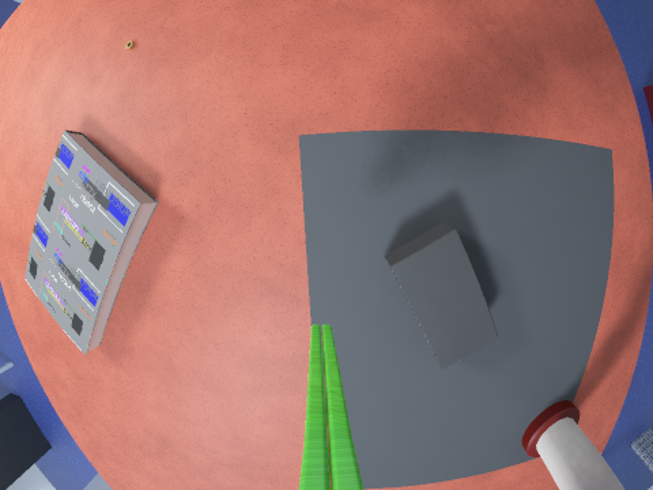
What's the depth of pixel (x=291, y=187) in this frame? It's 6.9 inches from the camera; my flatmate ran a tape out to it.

It's 6.9 inches away.

